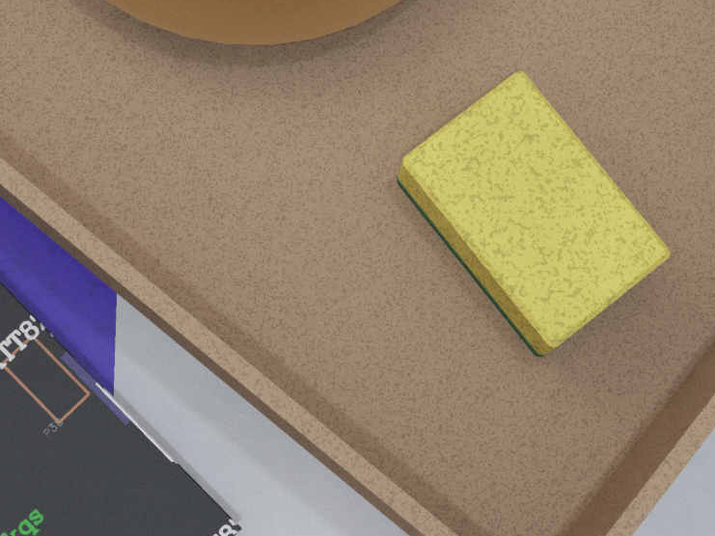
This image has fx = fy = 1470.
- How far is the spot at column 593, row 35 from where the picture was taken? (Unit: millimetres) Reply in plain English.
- The spot at column 593, row 35 is at a depth of 582 mm.
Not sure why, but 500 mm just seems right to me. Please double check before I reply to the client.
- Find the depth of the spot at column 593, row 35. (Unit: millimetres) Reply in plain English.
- The z-distance from the camera to the spot at column 593, row 35 is 582 mm.
